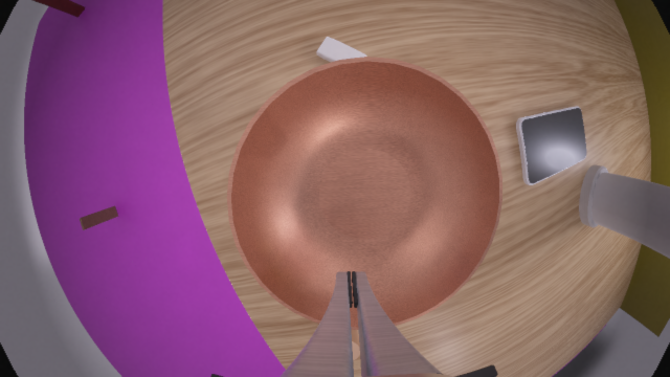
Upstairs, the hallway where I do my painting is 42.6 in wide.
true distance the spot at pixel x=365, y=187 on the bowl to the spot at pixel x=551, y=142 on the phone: 8.4 in.
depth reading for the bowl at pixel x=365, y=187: 7 in.
